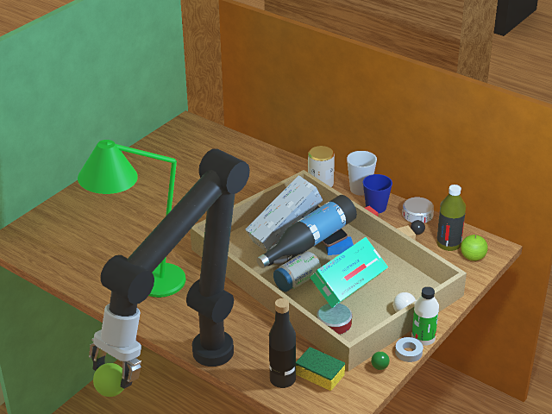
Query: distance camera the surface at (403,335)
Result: Approx. 254 cm.
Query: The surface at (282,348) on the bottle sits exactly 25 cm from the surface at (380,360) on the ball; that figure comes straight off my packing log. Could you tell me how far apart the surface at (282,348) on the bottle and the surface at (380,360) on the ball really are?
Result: 25 cm.
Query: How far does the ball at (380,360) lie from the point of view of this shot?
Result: Approx. 246 cm.
